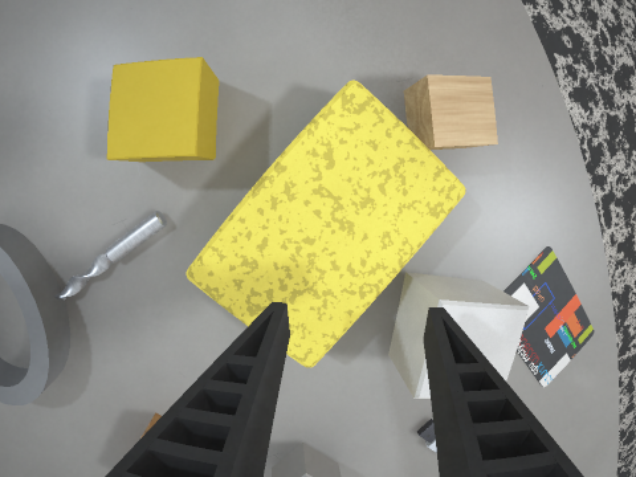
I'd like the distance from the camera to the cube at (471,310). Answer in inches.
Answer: 5.3
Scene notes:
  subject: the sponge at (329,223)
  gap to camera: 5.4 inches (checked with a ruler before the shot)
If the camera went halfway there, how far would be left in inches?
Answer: 2.7
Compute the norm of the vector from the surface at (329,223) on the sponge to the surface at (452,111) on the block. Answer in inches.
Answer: 2.6
